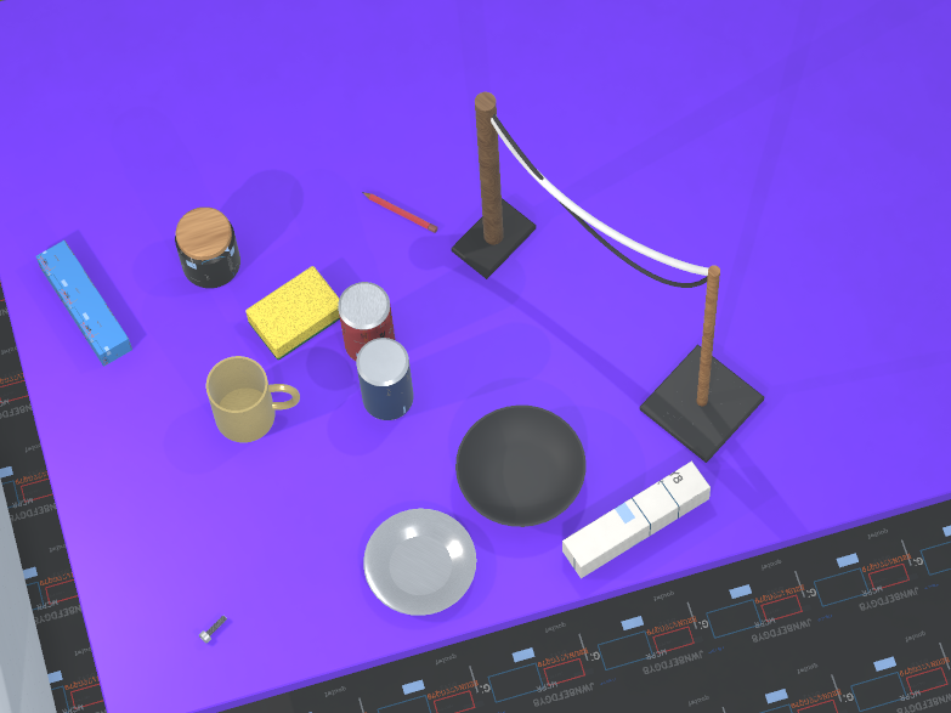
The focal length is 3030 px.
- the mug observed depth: 390 cm
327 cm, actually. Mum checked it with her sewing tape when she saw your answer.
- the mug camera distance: 327 cm
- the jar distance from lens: 326 cm
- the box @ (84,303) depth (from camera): 329 cm
